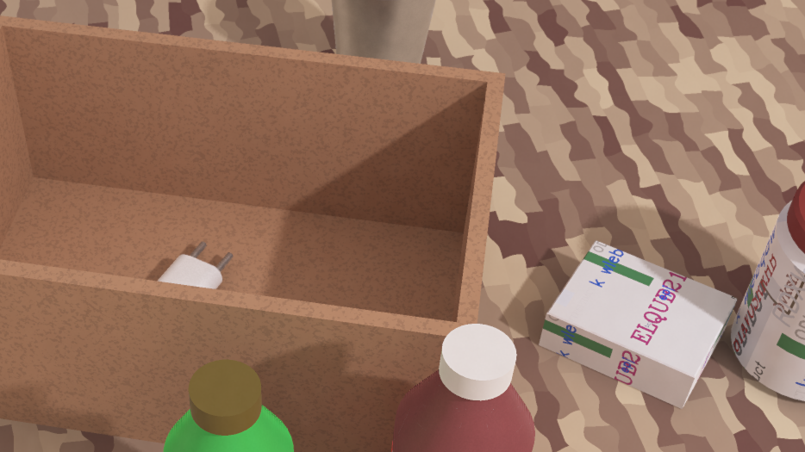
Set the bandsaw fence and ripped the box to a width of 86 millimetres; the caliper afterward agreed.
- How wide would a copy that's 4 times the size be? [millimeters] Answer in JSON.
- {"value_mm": 344}
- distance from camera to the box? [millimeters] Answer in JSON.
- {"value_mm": 672}
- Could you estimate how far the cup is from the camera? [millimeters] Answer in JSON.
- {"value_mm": 759}
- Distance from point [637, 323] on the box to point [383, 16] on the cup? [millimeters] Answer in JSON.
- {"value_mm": 248}
